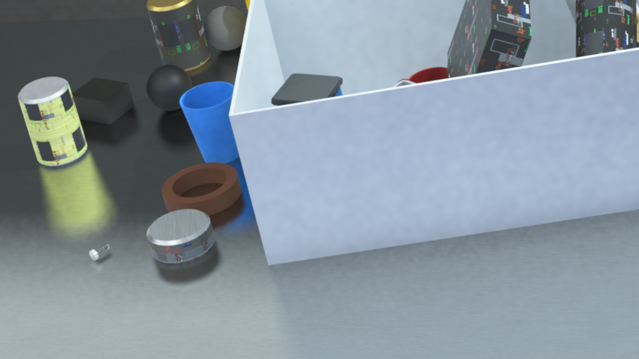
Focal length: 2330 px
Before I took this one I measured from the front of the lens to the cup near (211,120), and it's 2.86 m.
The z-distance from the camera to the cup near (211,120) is 2.86 m.
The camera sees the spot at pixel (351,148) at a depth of 2.58 m.
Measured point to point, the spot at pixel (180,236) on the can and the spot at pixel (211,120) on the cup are 0.21 m apart.
